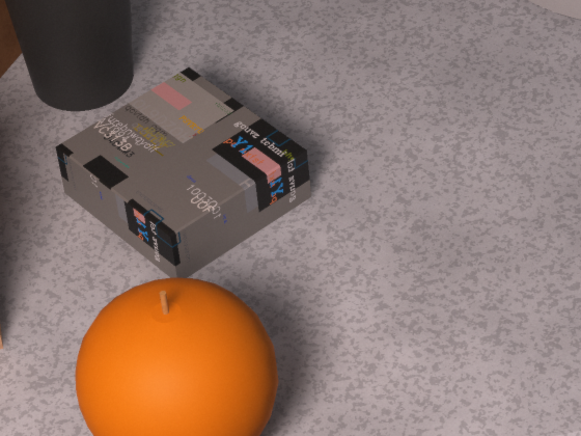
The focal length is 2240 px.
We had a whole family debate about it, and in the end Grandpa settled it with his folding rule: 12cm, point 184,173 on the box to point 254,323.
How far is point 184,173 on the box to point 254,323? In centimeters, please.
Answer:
12
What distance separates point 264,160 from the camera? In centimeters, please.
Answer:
91.1
